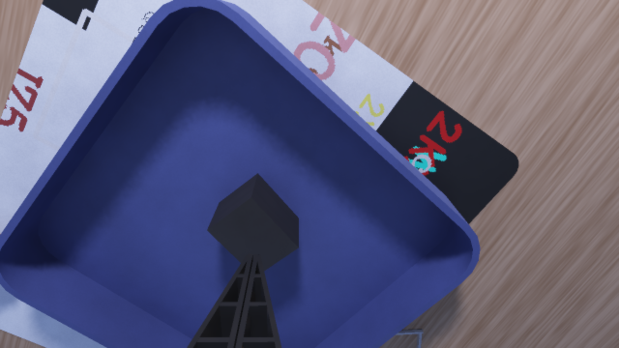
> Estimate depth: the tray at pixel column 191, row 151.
9.1 inches
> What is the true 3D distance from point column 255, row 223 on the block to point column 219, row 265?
2.8 inches
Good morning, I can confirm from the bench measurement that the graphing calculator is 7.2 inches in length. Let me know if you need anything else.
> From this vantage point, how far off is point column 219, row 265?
10.4 inches
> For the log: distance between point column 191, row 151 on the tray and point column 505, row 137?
7.7 inches
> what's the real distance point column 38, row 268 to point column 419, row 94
10.4 inches
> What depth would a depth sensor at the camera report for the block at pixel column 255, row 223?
8.3 inches
